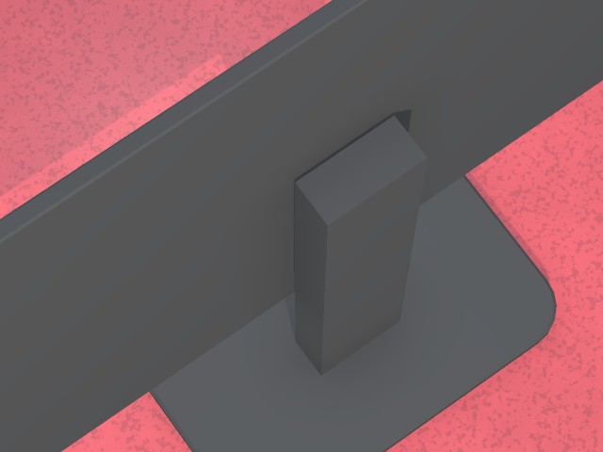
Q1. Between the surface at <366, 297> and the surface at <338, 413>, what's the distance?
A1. 10.9 centimetres

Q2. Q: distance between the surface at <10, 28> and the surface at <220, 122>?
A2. 47.8 centimetres

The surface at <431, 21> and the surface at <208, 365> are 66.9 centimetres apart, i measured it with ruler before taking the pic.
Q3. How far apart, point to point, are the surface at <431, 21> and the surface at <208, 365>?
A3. 66.9 centimetres

